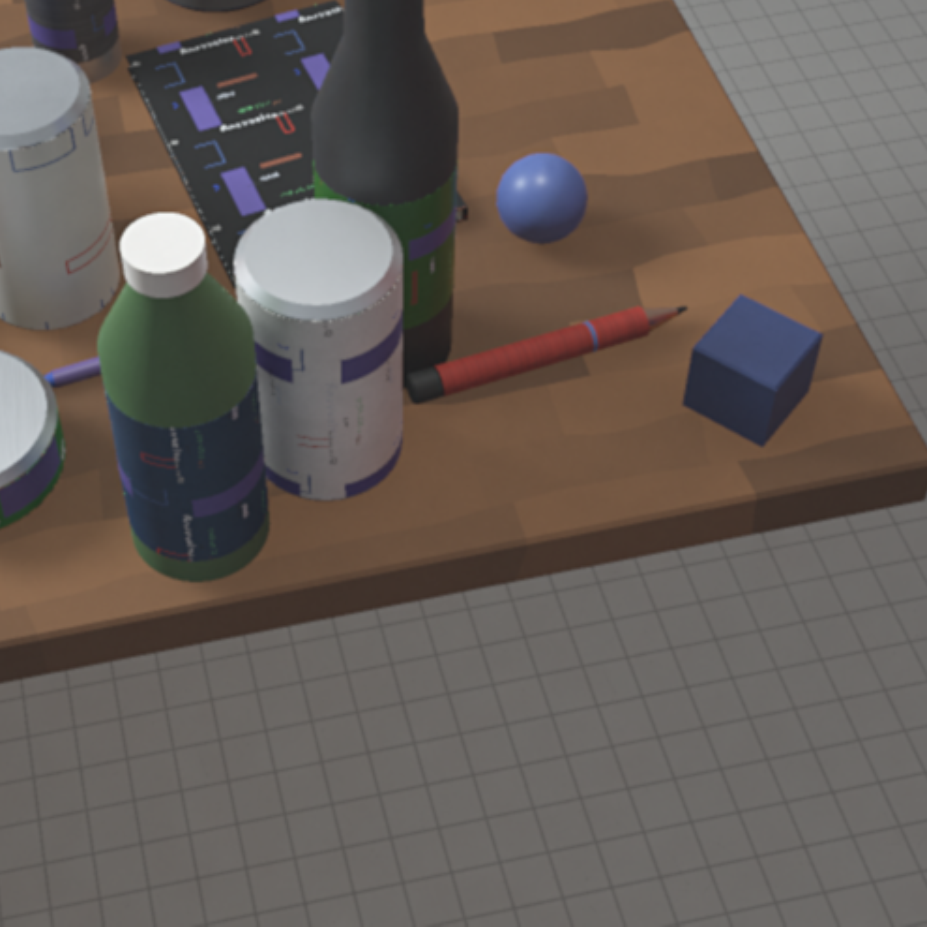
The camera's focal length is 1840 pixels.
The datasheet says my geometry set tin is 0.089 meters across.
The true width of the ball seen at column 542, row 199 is 0.042 meters.
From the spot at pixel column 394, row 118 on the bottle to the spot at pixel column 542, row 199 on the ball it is 0.159 meters.
